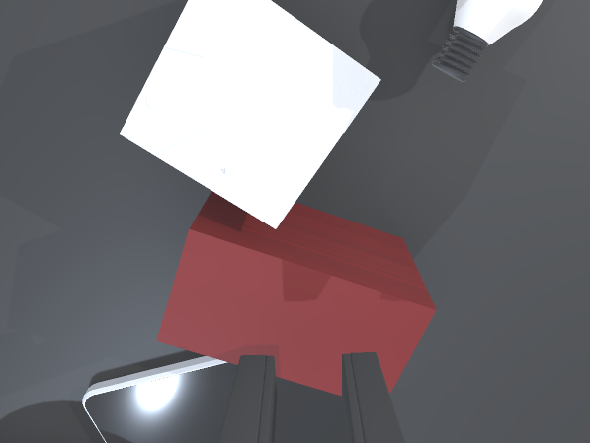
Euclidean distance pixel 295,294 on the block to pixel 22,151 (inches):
5
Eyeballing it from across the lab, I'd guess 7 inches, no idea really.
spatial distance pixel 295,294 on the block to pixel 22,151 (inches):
5
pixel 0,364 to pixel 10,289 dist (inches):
2
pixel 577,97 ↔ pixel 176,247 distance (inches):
7
